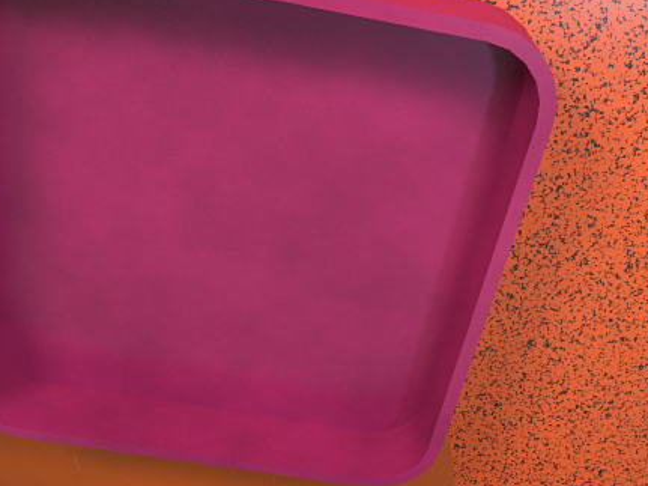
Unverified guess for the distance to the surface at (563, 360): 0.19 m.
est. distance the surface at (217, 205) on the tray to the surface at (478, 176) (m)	0.119
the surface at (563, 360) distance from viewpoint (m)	0.38
